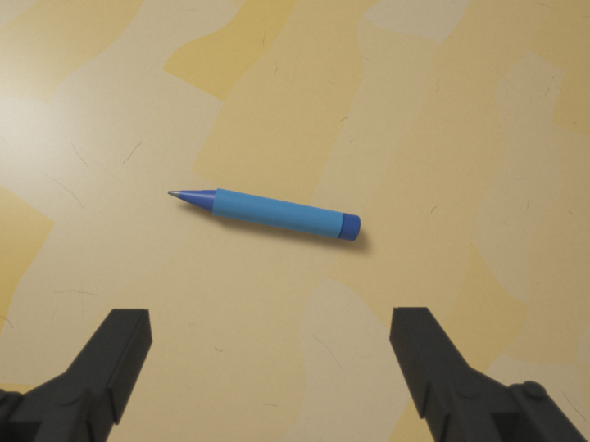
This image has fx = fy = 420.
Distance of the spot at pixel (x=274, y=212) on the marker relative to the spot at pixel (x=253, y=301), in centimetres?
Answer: ~4.6 cm
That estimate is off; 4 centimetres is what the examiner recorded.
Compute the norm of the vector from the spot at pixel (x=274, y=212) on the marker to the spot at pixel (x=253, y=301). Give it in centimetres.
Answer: 4 cm
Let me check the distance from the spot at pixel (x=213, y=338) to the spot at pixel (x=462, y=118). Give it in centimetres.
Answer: ~17.6 cm
